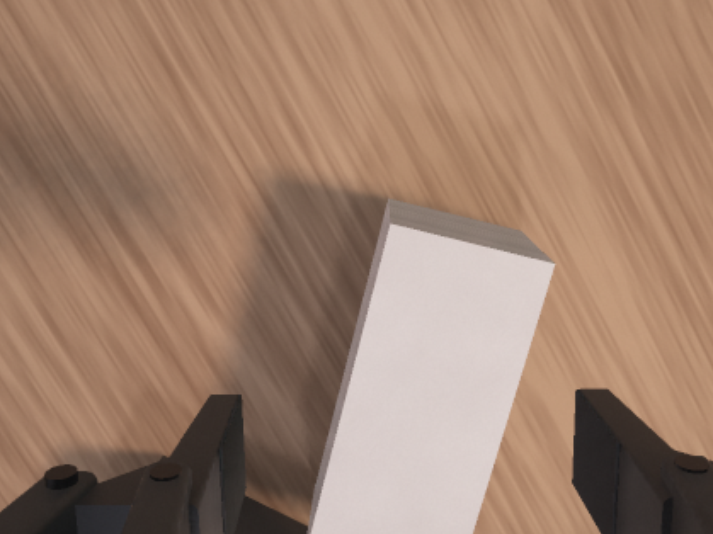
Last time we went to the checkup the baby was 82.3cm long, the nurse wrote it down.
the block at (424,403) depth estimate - 22.9cm
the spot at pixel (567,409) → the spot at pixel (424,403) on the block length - 8.1cm
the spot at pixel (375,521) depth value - 23.9cm
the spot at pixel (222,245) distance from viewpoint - 27.4cm
